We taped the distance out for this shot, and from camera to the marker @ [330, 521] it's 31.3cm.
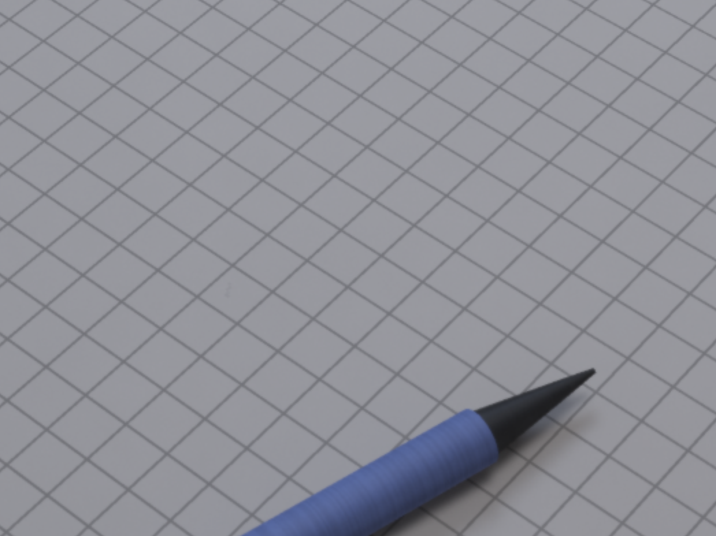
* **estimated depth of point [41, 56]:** 38.3cm
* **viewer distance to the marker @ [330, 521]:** 31.3cm
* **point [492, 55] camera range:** 38.4cm
